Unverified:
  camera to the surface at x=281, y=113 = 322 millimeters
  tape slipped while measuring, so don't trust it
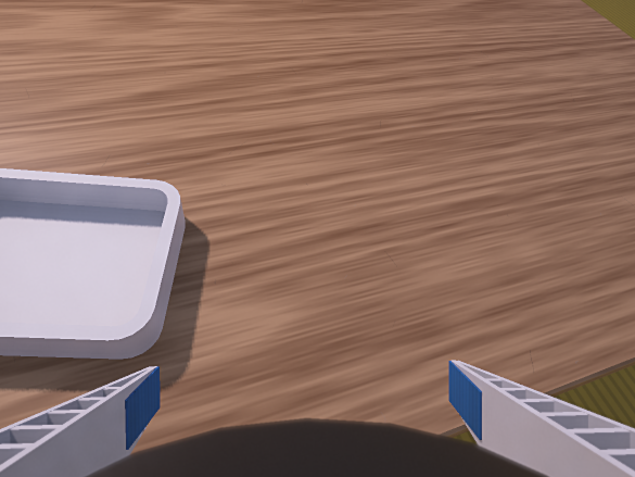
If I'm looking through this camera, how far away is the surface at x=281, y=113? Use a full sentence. The camera sees the surface at x=281, y=113 at a depth of 376 millimeters.
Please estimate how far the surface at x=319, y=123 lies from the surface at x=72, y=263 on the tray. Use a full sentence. A string stretched from the surface at x=72, y=263 on the tray to the surface at x=319, y=123 would measure 220 millimeters.
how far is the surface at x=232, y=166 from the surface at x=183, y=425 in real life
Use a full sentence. The Euclidean distance from the surface at x=183, y=425 to the surface at x=232, y=166 measures 186 millimeters.
